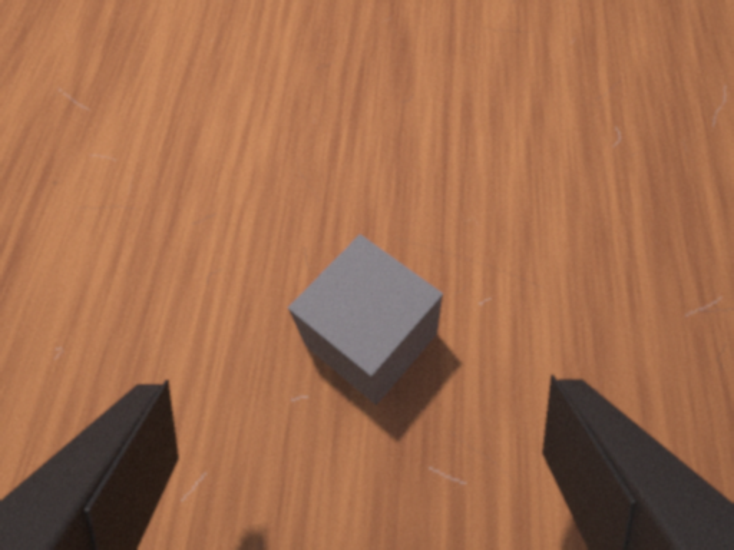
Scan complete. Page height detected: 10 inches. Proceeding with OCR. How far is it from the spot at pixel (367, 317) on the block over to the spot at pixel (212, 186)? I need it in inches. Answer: 3.2 inches.
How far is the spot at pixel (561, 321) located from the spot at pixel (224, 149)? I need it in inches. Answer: 4.7 inches.
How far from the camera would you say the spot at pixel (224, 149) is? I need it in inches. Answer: 7.6 inches.
